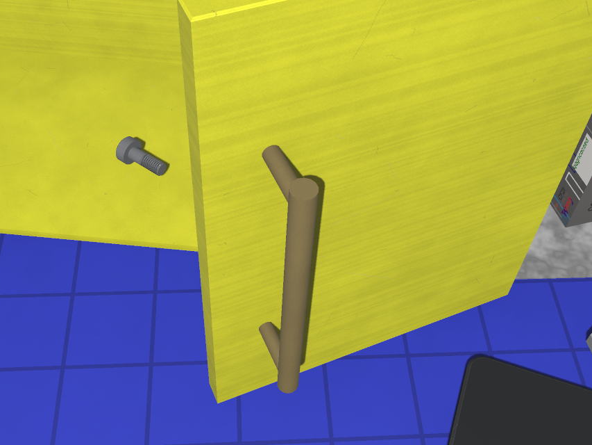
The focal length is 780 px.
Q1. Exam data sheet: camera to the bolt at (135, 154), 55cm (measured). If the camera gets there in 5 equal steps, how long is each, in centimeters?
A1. 11cm

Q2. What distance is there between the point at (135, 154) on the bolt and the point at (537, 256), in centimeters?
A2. 29cm

